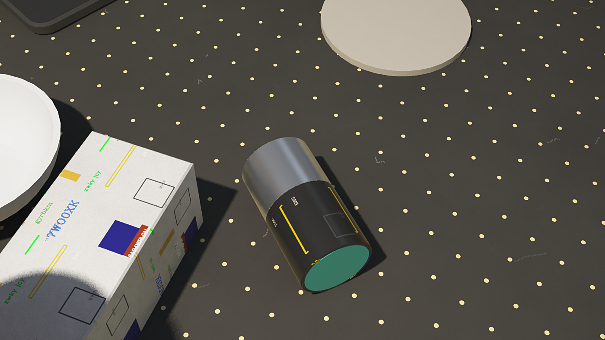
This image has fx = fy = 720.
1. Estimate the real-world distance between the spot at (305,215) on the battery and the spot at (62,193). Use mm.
96 mm
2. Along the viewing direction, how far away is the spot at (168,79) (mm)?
381 mm
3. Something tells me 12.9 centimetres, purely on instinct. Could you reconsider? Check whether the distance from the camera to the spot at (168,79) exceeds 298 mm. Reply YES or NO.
YES
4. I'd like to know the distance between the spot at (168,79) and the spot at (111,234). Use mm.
133 mm
